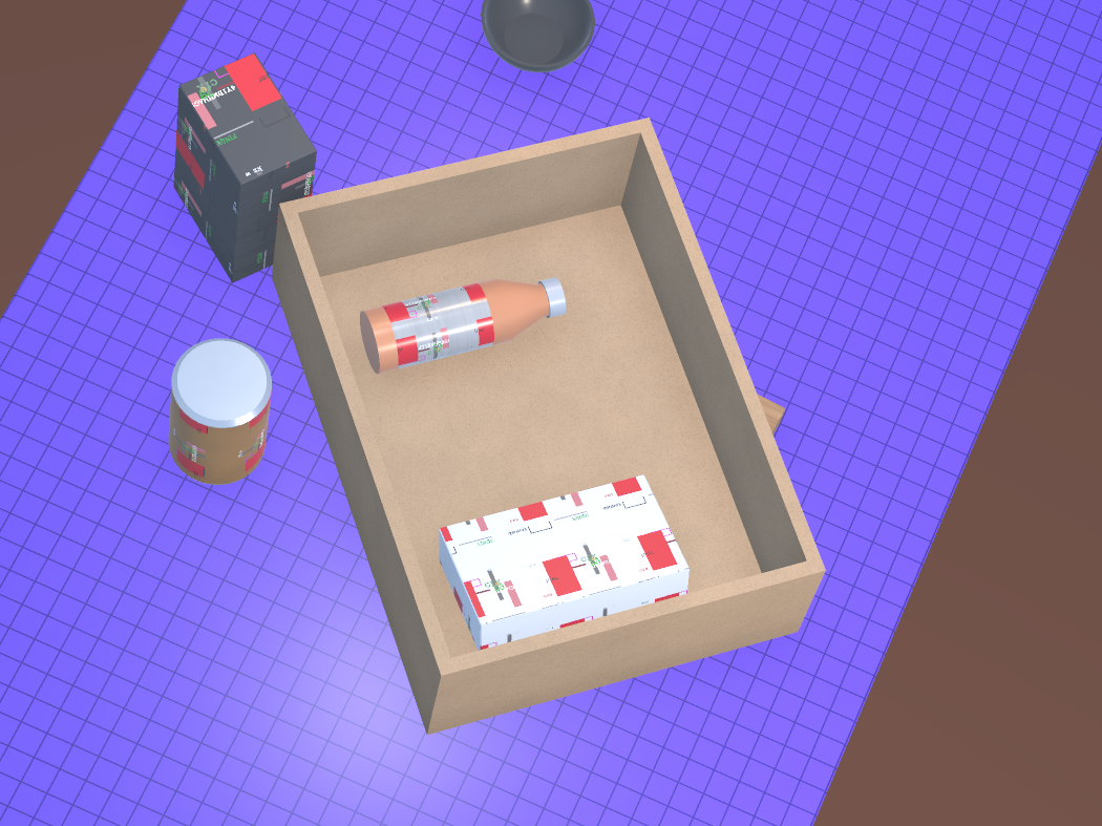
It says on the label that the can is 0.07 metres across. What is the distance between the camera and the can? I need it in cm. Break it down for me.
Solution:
True span = 7.0 cm (your figure)
Edge pixels: (171, 408), (268, 414)
Span in the image = sqrt((268 - 171)^2 + (414 - 408)^2) = 97 px
Focal length: about 3690 px
Distance = focal length * true span / span in the image = 3690 * 7.0 / 97 = 266.3 cm
